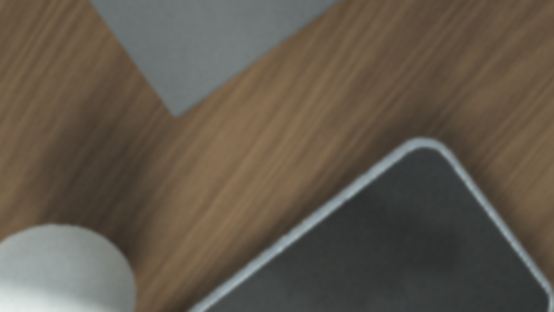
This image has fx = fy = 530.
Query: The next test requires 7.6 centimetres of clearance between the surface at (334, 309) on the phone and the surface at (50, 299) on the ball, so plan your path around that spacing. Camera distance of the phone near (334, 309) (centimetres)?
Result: 15 centimetres
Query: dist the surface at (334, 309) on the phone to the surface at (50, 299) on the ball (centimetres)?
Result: 7.3 centimetres
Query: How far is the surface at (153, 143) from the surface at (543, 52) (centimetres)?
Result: 11.5 centimetres
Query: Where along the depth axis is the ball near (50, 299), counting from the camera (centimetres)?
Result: 12.9 centimetres
